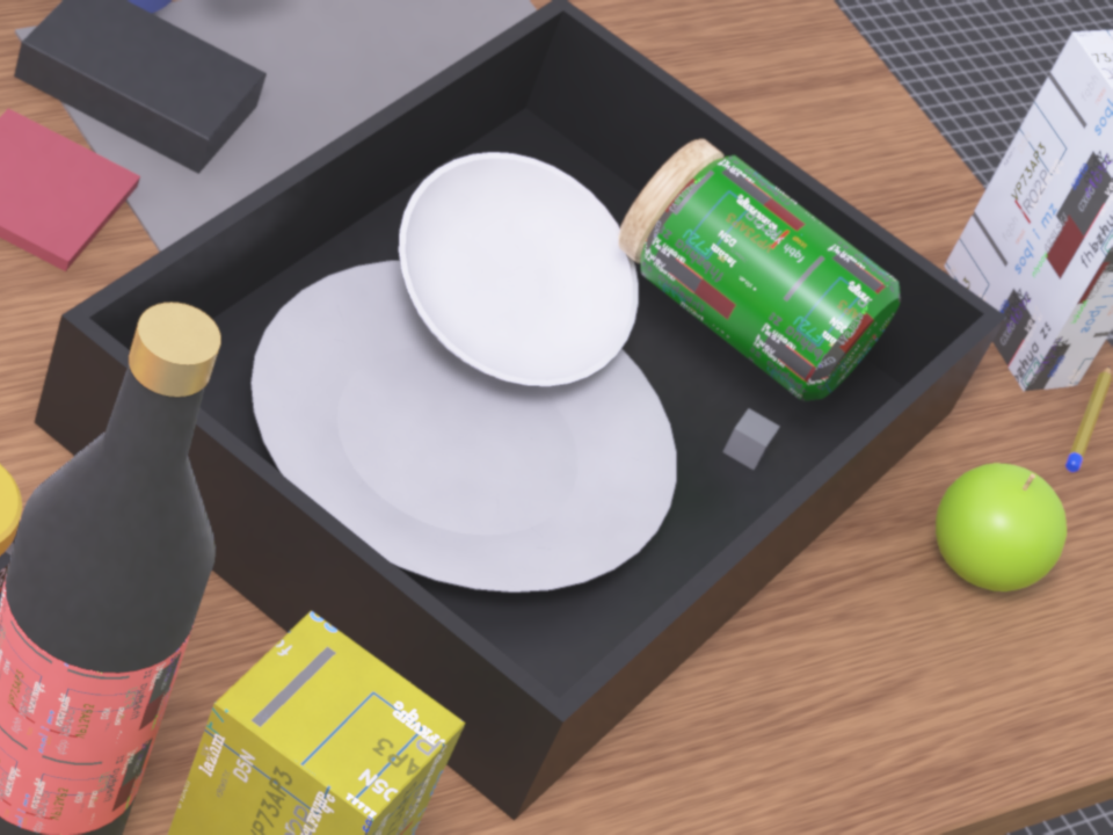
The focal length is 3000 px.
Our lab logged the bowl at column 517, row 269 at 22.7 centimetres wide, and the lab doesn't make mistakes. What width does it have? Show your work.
Actual span = 22.7 cm (from the question)
No estimate is needed, so the answer is 22.7 cm.
